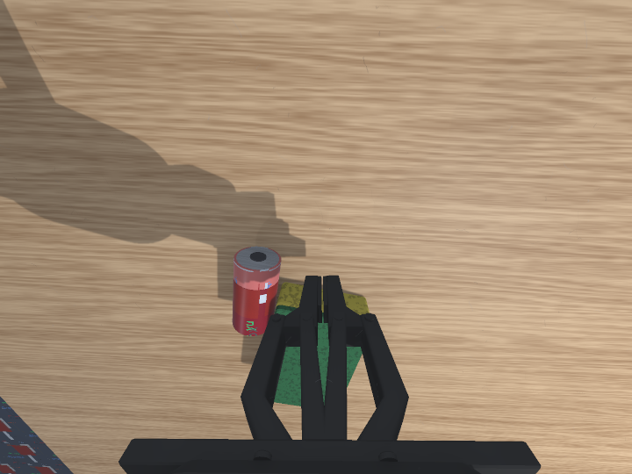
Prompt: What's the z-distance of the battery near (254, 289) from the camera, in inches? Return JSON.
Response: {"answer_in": 6.1}

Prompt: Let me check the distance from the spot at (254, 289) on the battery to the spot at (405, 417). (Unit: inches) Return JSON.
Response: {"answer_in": 10.4}

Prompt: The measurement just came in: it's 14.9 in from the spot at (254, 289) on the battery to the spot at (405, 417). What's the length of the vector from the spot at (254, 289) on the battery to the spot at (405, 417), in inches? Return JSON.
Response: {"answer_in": 14.9}

